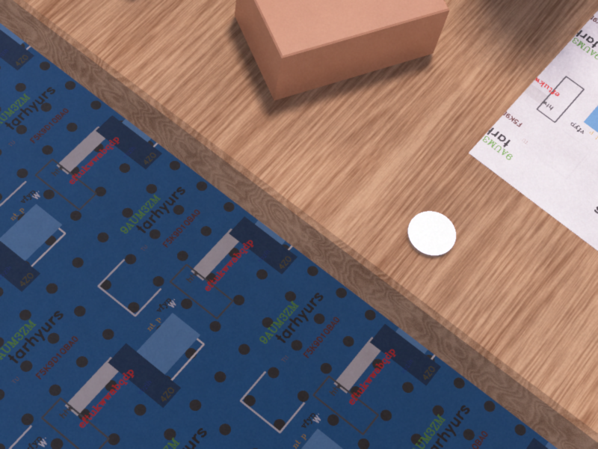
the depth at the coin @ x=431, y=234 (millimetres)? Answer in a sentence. It's 435 millimetres away.
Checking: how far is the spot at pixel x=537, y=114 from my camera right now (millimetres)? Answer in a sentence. I'd estimate 466 millimetres.
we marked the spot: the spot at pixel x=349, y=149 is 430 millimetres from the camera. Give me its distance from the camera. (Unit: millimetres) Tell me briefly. Depth: 430 millimetres.
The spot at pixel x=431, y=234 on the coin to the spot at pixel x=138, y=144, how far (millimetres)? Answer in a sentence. I get 898 millimetres.
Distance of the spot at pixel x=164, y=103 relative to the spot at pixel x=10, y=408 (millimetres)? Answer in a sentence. I get 776 millimetres.
